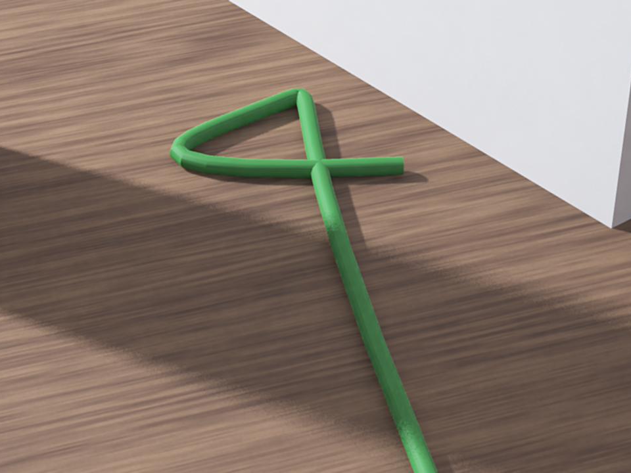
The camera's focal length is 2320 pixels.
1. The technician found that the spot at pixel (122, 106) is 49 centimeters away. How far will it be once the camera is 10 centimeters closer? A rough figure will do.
39 centimeters
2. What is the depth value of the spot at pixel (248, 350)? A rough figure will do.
Roughly 42 centimeters
